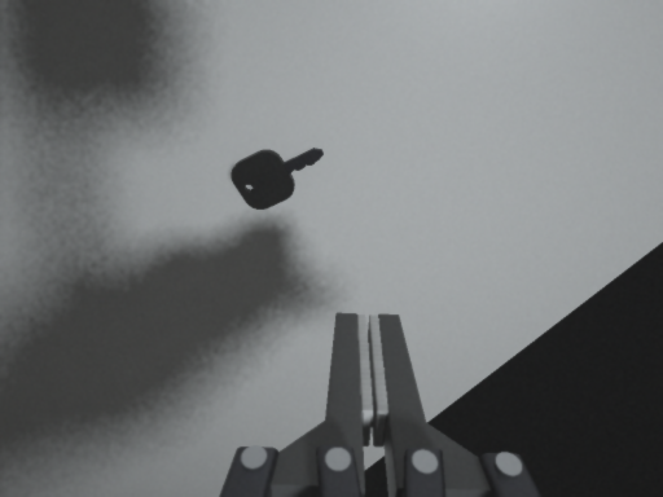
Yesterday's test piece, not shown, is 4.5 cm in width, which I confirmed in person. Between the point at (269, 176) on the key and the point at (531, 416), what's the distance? 137.1 cm.
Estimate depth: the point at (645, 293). 110.2 cm.
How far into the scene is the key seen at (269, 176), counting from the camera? 22 cm.
